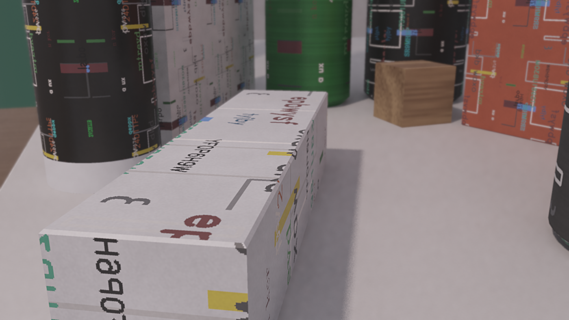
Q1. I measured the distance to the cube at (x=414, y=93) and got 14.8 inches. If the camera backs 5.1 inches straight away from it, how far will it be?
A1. 19.9 inches

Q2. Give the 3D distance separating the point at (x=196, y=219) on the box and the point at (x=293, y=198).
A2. 2.3 inches

